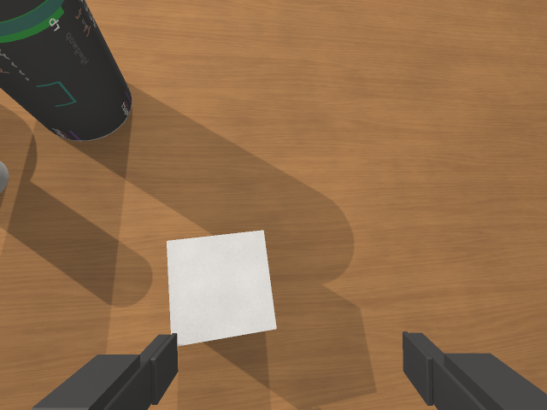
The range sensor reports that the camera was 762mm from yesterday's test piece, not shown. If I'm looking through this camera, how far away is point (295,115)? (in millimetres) Approximately 250mm
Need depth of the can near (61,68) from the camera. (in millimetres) Approximately 152mm
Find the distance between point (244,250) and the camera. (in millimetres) Approximately 161mm
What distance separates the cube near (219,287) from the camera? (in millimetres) Approximately 153mm
